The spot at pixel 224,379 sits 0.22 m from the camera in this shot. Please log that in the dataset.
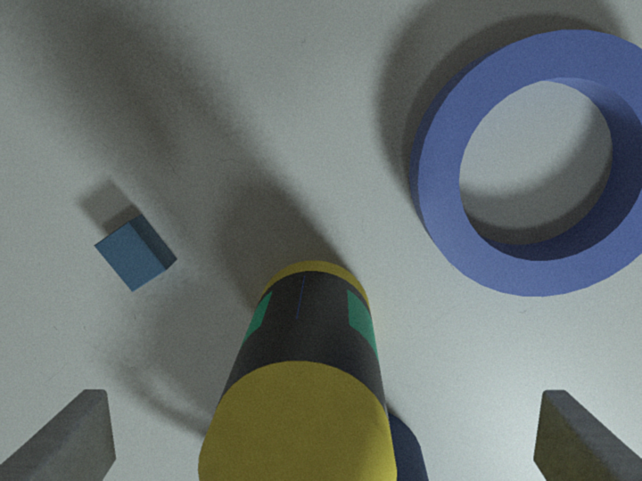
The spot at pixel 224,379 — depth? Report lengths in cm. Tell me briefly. The stated value is 22 centimeters.
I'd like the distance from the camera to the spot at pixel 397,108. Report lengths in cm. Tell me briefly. 18 centimeters.
